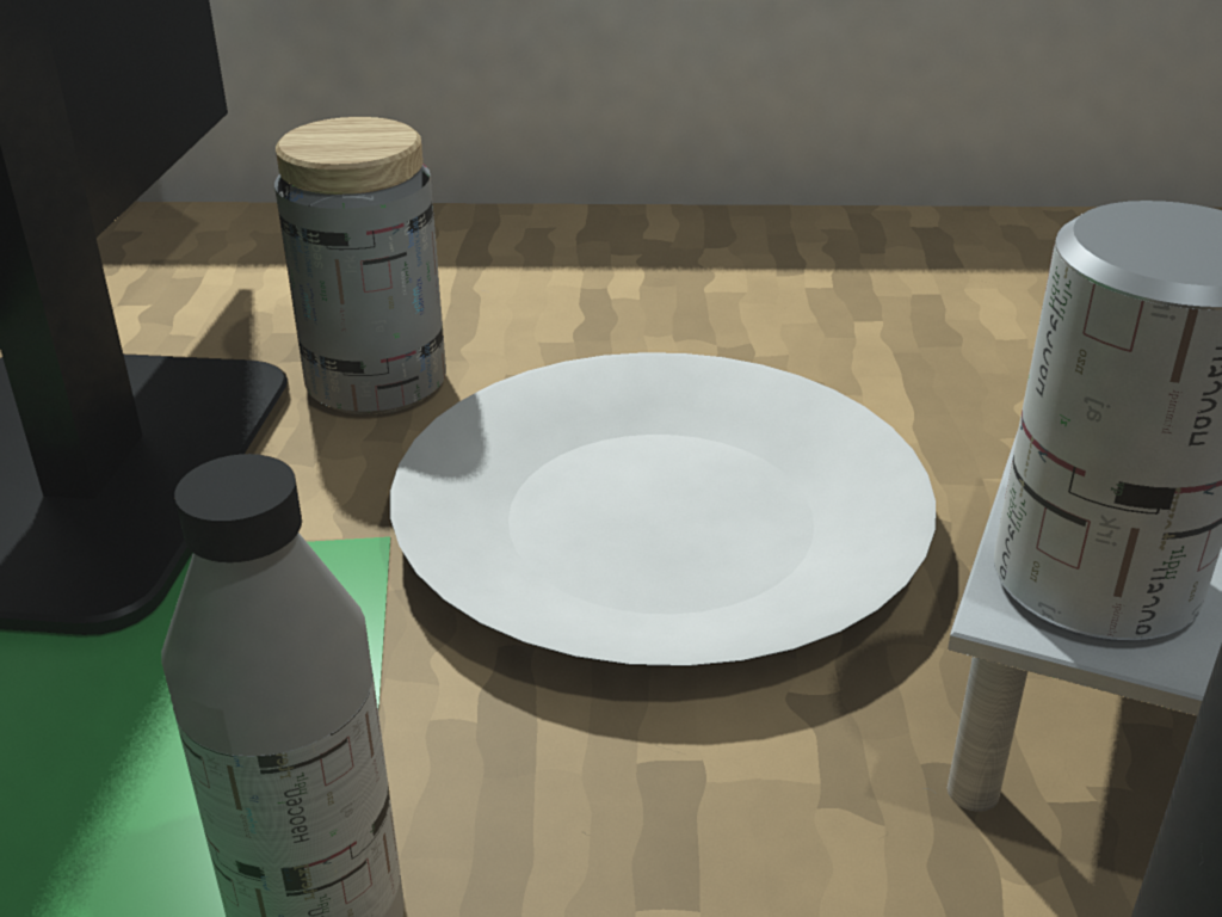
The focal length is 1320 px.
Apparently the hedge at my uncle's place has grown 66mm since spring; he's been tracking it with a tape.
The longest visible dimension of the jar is 149mm.
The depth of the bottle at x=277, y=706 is 341mm.
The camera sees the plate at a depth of 611mm.
